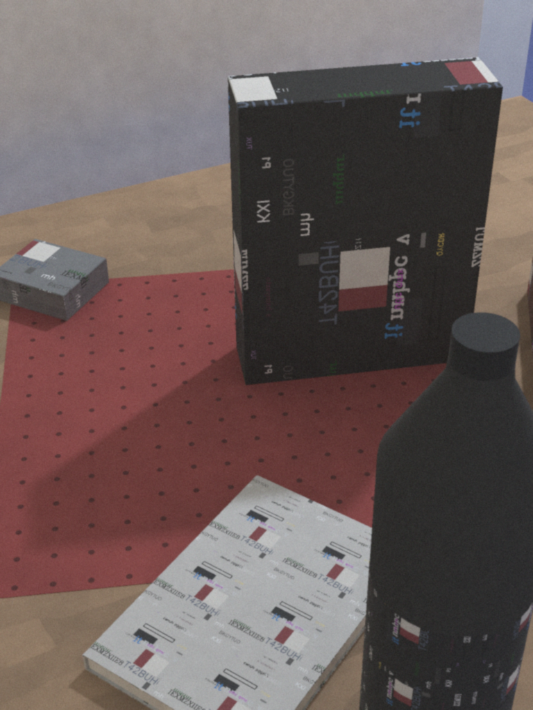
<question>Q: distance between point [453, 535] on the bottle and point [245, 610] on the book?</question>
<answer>26.7 centimetres</answer>
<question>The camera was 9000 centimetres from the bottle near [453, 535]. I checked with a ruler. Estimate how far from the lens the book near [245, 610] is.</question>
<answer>73.9 centimetres</answer>
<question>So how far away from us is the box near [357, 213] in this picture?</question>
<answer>86.6 centimetres</answer>
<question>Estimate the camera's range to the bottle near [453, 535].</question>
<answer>That 9000 centimetres doesn't fit this picture. I'd estimate 50.7 centimetres.</answer>
